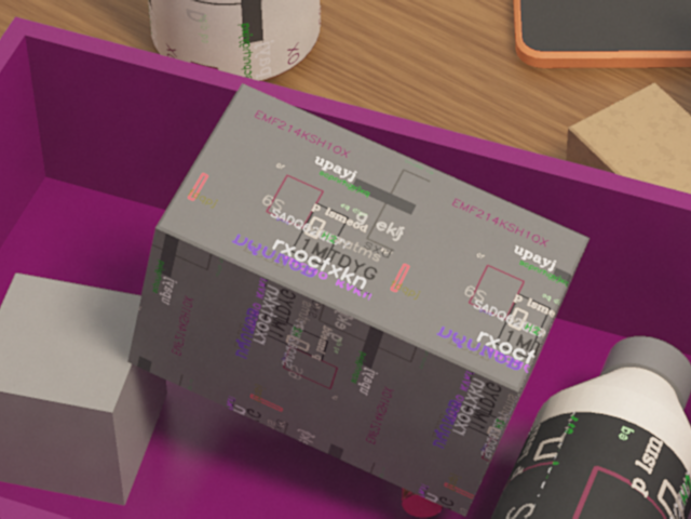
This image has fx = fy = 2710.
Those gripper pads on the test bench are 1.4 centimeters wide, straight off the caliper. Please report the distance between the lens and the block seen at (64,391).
About 87.4 centimeters.

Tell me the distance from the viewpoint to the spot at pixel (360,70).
About 104.6 centimeters.

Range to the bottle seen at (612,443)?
About 84.1 centimeters.

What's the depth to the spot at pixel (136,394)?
About 89.5 centimeters.

